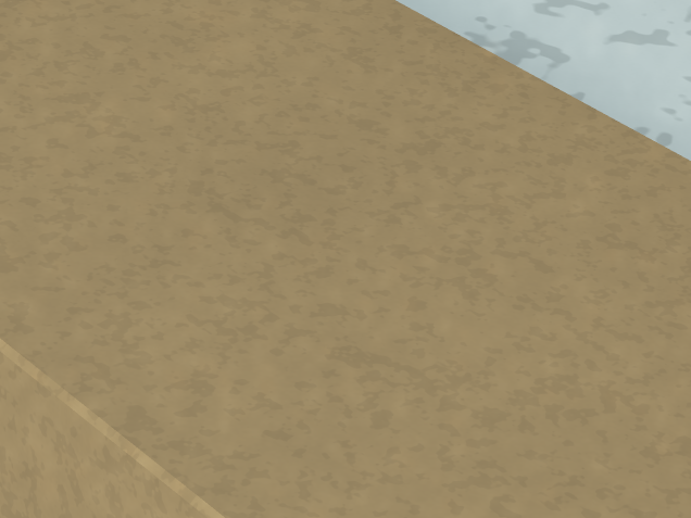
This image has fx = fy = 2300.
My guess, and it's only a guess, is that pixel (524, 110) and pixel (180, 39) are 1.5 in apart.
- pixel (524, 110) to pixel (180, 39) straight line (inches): 2
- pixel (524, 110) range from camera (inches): 12.6
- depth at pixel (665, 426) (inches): 10
